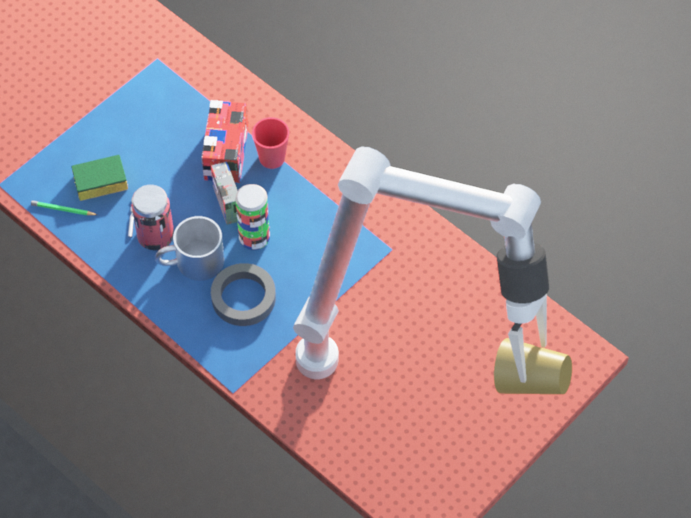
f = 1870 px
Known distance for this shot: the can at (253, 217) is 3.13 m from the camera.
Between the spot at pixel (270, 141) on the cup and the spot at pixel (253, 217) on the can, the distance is 0.23 m.
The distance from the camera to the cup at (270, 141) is 3.32 m.
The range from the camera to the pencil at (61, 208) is 3.26 m.
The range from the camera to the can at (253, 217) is 3.13 m.
